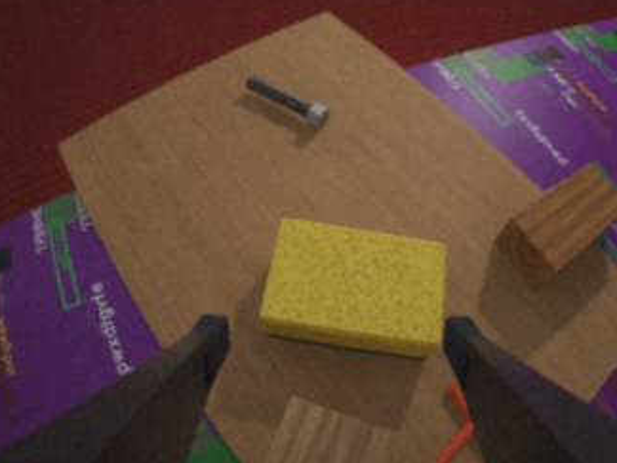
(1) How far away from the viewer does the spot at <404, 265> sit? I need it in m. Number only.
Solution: 0.233
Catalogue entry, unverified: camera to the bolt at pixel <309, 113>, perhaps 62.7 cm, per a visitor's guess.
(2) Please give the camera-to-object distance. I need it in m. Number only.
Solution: 0.307
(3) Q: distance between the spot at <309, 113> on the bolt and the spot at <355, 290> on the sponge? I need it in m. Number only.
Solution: 0.139
